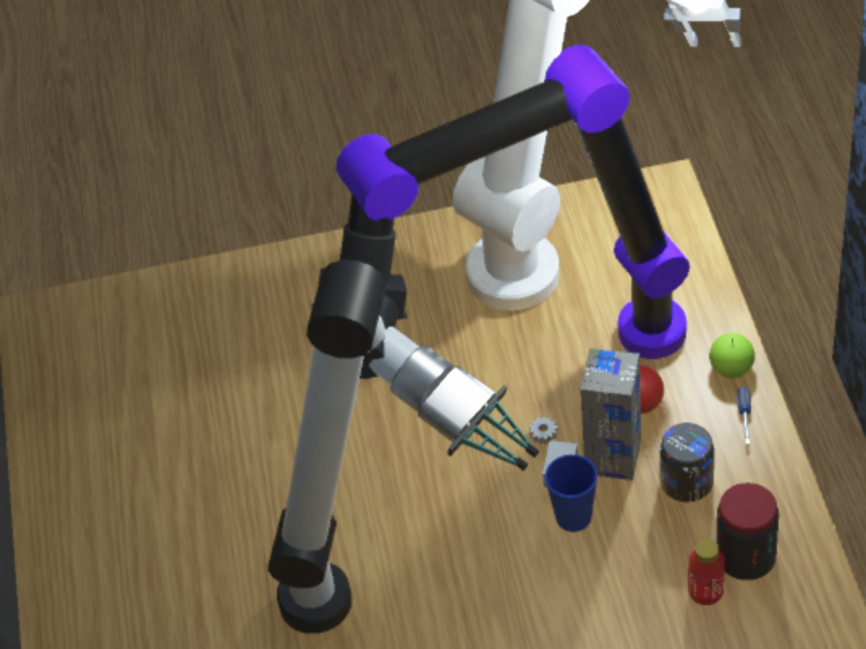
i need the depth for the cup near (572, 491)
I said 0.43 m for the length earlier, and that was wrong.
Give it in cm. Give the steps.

True span ≈ 10.6 cm
Edges: (571, 455), (571, 531)
Apparent span = 531 − 455 = 76 px
Focal length ≈ 2060 px
Distance from the camera = focal length × true span / apparent span = 2060 × 10.6 / 76 = 287.3 cm
